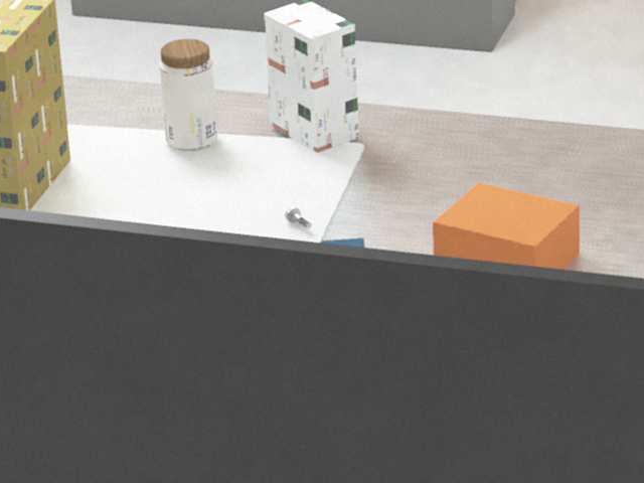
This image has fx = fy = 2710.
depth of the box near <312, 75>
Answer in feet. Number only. 10.7
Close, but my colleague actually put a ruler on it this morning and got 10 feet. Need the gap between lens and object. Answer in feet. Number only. 10
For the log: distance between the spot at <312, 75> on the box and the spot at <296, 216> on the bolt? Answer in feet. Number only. 0.6
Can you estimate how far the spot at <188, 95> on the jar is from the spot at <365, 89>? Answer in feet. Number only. 5.3
